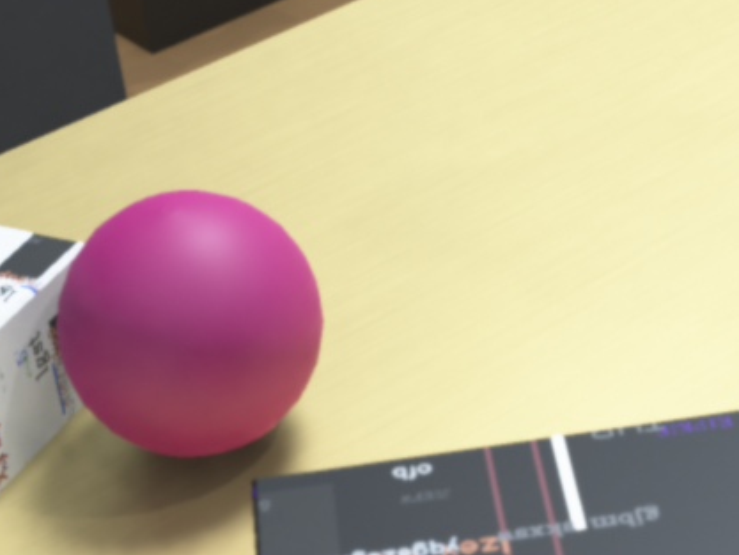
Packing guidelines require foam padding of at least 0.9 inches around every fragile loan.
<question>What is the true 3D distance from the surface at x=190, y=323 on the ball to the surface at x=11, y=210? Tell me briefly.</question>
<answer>4.4 inches</answer>
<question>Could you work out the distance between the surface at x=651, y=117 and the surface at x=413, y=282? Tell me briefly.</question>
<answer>Around 2.7 inches, point to point.</answer>
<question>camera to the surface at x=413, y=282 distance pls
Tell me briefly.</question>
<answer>I'd say 16 inches.</answer>
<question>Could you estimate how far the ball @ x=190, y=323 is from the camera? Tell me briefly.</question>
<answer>Around 13.5 inches.</answer>
